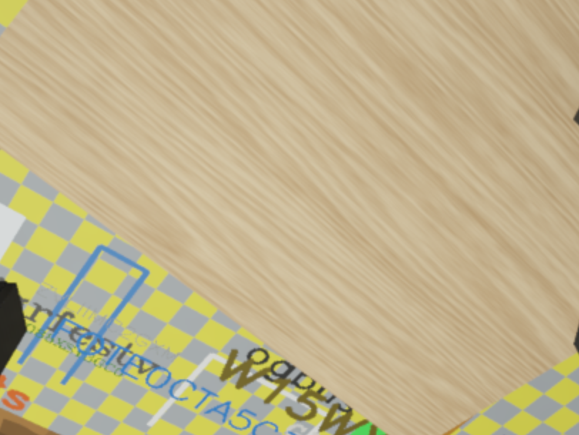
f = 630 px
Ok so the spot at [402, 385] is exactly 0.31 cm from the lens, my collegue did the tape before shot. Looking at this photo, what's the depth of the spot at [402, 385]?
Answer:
I think there's been a mix-up: it looks like 0.31 metres, not 0.31 cm.
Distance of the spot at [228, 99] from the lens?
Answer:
Estimated at 0.233 metres.
